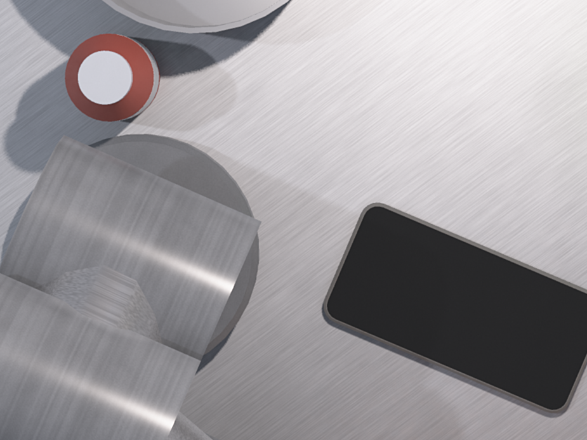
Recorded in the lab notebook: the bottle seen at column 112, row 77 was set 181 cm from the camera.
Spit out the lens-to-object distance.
The camera is 181 cm from the bottle seen at column 112, row 77.
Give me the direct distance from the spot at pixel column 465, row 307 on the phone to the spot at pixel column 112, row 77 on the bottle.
I get 27 cm.
